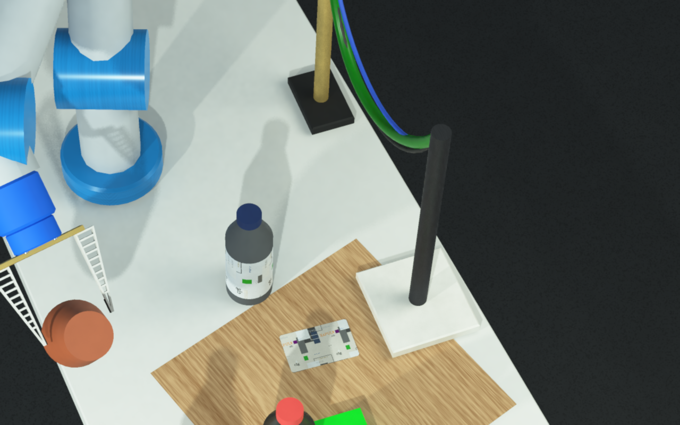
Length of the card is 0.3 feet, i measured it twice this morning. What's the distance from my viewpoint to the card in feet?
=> 7.7
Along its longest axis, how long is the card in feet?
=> 0.3
